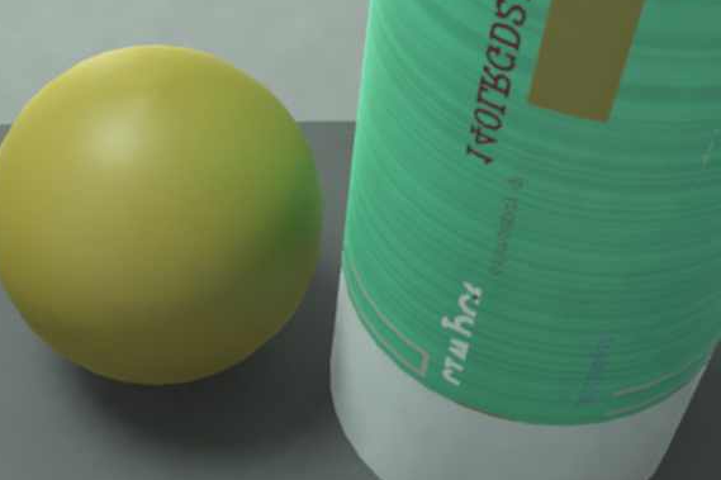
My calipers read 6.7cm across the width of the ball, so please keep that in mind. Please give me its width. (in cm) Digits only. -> 6.7
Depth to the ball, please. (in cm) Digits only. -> 25.4
